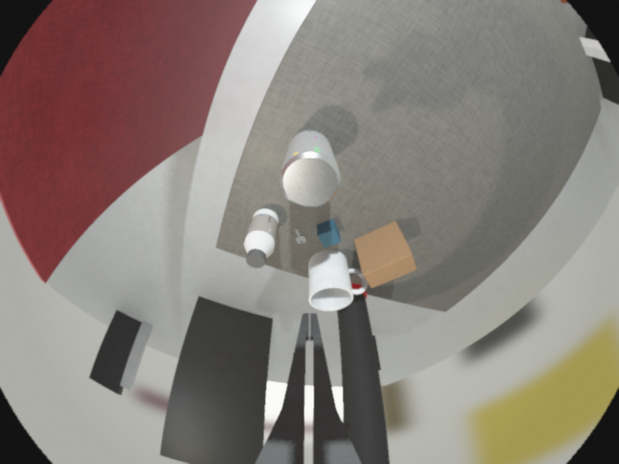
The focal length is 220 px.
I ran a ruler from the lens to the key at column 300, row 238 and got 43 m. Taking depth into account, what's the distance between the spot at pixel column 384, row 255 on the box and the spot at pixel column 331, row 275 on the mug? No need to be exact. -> 11 centimetres
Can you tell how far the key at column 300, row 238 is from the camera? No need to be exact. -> Roughly 43 centimetres. The 43 m figure must have the wrong number or unit.
